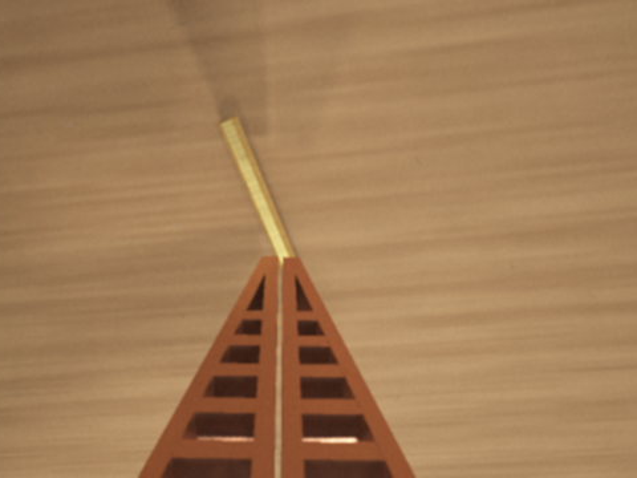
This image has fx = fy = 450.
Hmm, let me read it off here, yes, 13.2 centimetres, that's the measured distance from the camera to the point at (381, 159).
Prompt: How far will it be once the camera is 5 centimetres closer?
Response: It works out to 8.2 centimetres.

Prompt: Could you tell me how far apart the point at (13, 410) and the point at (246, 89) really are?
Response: Straight line: 15.7 centimetres.

